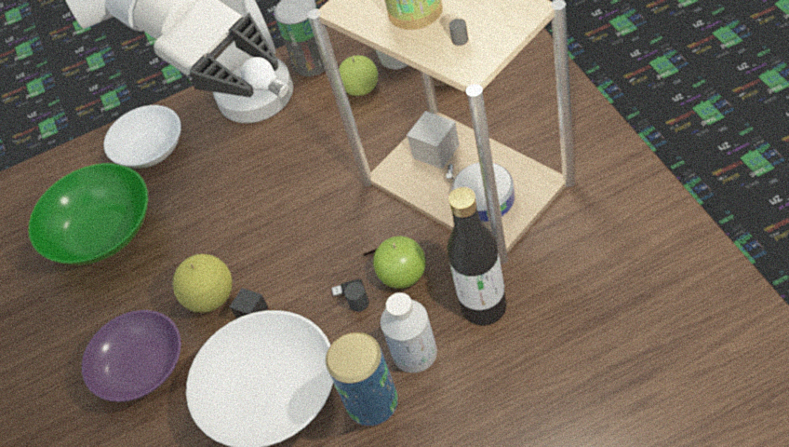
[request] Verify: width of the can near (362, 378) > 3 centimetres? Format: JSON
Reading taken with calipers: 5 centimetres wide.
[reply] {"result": true}
